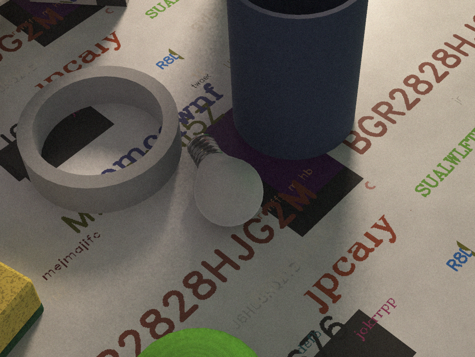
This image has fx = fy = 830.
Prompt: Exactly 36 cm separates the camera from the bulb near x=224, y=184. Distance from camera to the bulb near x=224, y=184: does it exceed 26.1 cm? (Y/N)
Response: Y

